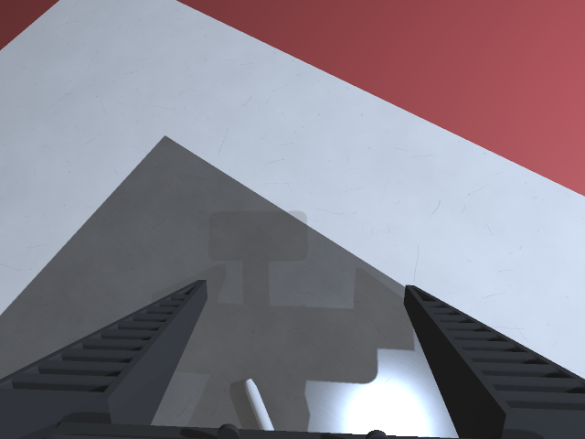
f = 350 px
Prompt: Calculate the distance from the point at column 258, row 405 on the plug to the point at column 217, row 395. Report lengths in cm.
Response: Close to 3.8 cm.

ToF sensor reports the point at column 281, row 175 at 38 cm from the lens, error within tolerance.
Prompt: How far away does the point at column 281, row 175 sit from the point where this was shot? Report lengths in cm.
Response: It's 38 cm.

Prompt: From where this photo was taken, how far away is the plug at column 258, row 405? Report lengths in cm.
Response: 29.1 cm.

